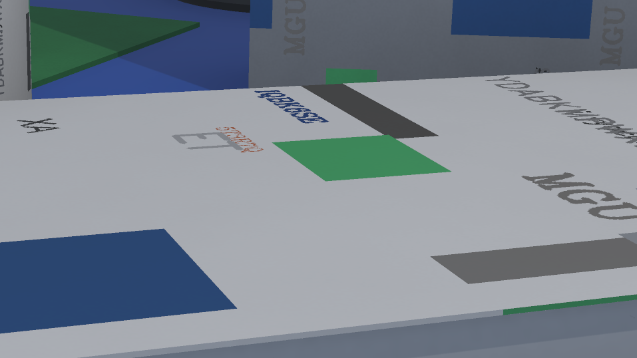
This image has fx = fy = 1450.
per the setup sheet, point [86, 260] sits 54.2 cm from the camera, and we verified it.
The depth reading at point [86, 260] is 54.2 cm.
